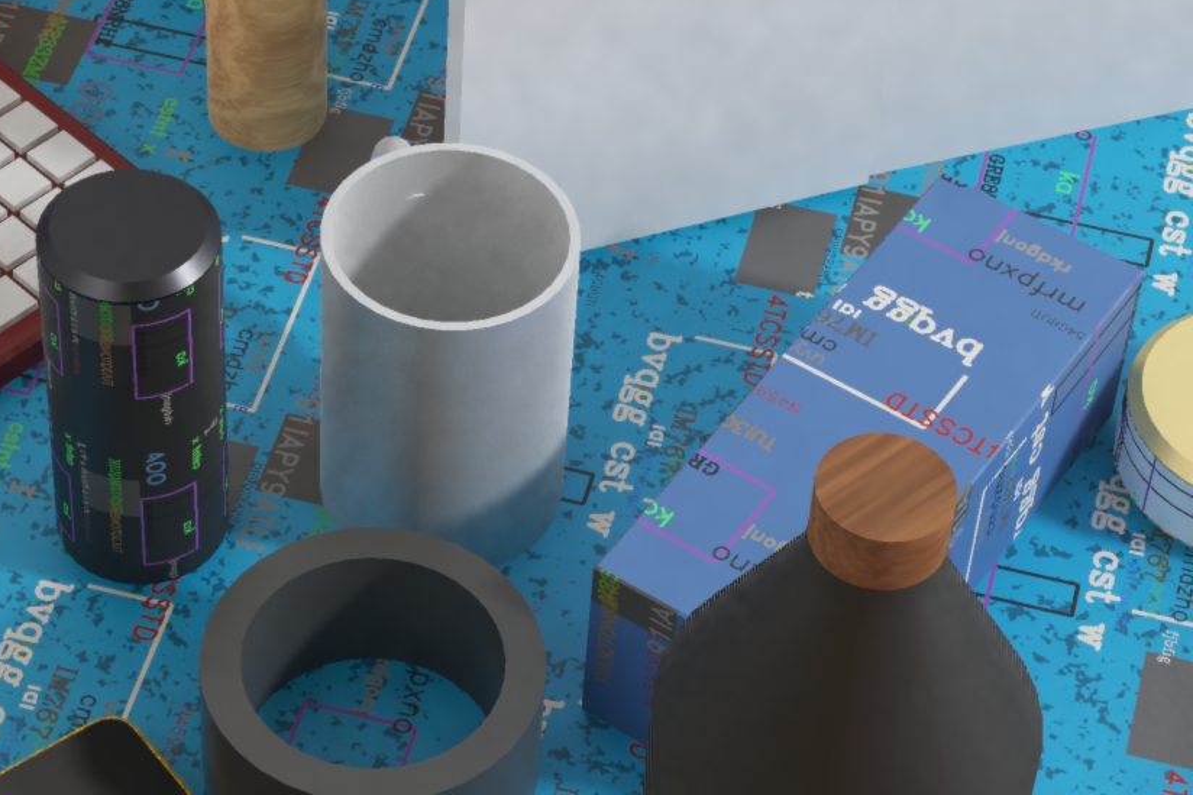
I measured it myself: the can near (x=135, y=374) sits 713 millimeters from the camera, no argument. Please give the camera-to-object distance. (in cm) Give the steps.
Depth ≈ 71.3 cm (given)
So the depth is 71.3 cm.
